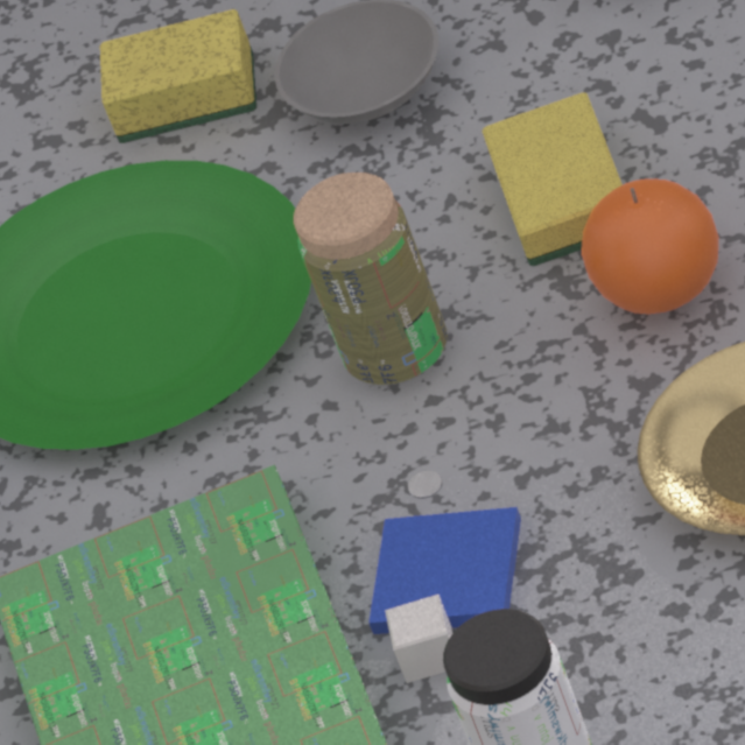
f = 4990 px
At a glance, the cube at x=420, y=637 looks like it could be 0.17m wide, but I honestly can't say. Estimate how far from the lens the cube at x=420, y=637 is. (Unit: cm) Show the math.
True span ≈ 3.3 cm
Edge pixels: (393, 647), (452, 629)
Span in the image = √((452 − 393)² + (647 − 629)²) = 62 px
Distance = focal length × true span / span in the image = 4990 × 3.3 / 62 = 265.6 cm
